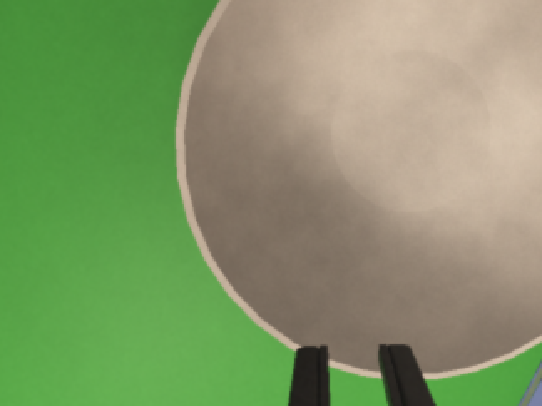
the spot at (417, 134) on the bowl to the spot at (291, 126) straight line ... 5.6 centimeters.
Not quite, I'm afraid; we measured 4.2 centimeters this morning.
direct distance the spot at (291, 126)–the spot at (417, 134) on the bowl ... 4.2 centimeters.
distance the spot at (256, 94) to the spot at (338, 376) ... 11.9 centimeters.
